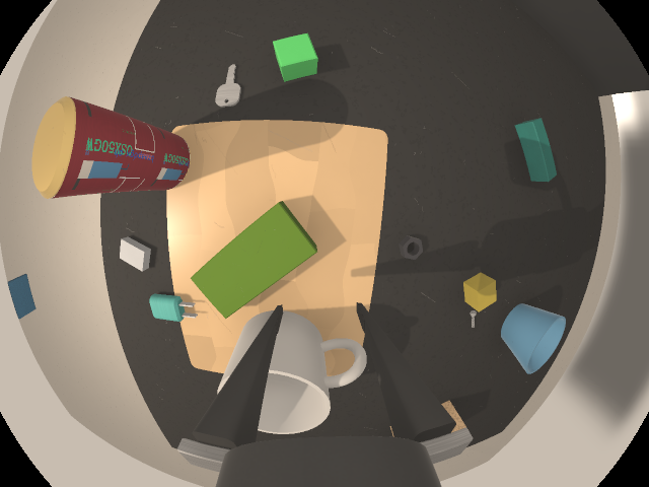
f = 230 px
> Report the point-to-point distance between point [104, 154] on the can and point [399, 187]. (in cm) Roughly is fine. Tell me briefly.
About 22 cm.
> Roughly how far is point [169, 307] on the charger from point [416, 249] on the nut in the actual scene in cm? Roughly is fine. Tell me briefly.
Close to 25 cm.
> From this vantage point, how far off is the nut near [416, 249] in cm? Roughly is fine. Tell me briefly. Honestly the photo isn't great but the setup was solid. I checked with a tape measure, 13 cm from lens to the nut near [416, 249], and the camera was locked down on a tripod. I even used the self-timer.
13 cm, as you mentioned.
